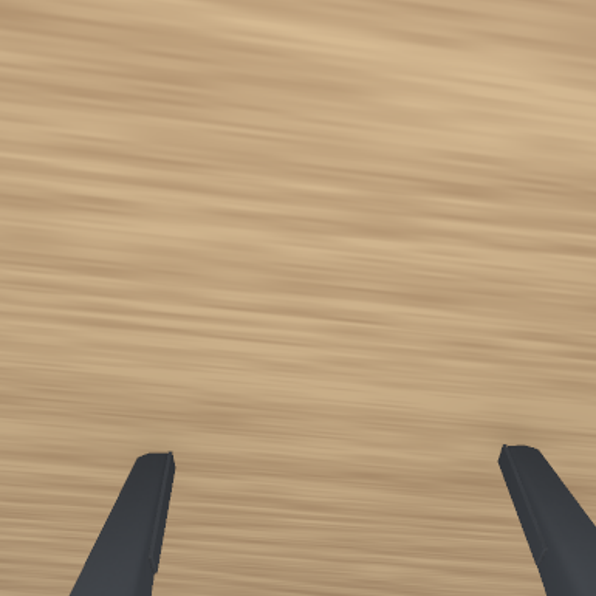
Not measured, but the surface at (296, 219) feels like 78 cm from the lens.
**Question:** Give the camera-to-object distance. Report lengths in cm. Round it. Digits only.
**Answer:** 9

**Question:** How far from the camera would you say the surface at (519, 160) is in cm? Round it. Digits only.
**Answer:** 9

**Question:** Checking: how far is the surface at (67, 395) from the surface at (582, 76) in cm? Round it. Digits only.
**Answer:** 11

